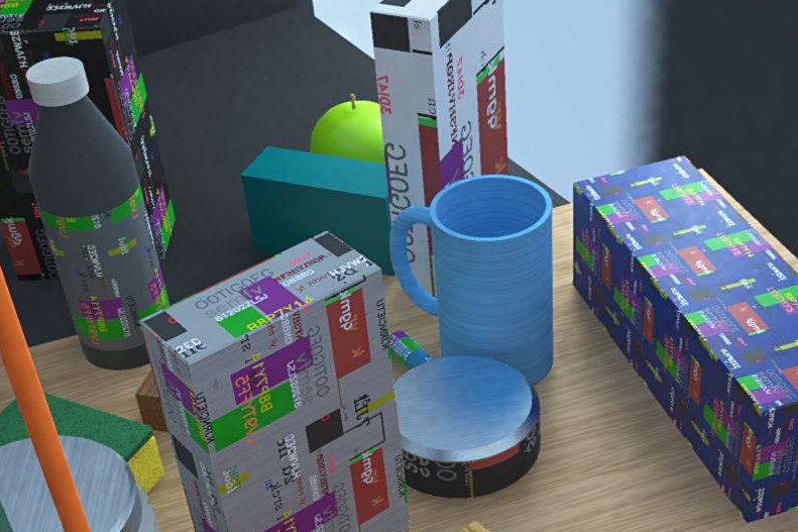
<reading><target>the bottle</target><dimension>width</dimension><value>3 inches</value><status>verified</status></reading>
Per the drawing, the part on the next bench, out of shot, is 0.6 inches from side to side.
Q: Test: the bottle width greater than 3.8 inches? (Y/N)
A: N
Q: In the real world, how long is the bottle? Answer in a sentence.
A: The true length of the bottle, not its pixel size, is 9.8 inches.
